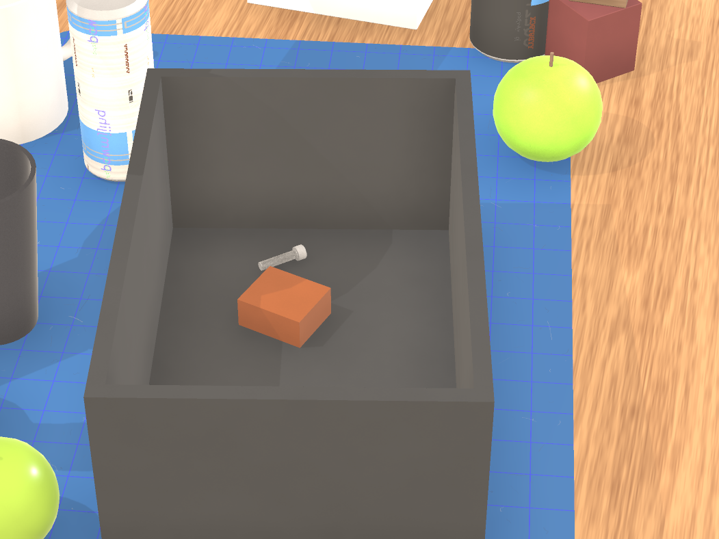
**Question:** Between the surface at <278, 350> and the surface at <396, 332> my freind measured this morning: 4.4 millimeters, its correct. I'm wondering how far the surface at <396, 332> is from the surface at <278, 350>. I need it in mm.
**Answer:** It looks closer to 73 millimeters, so I'd double-check that 4.4 millimeters.

